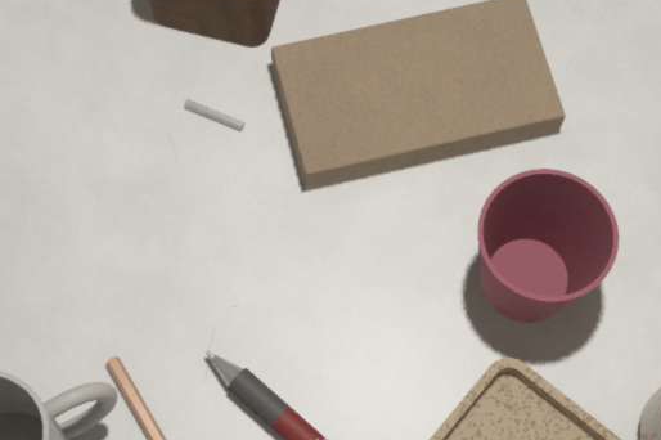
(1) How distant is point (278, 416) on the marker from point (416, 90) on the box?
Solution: Approx. 21.9 cm.
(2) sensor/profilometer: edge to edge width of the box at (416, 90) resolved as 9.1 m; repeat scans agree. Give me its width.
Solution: About 9.1 cm, going by the photo. Is 9.1 m a typo?
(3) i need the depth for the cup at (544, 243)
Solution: Approx. 85.4 cm.
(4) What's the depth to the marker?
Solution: Approx. 80.2 cm.
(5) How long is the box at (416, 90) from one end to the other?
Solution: Approx. 16.6 cm.
